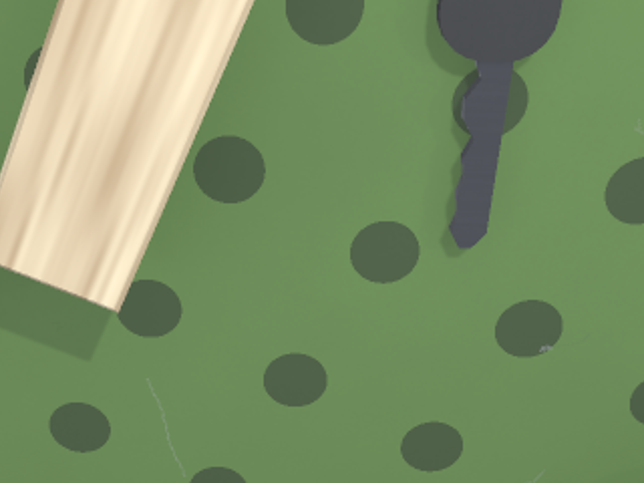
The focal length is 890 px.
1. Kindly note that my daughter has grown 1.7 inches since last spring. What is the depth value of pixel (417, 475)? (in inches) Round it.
7 inches
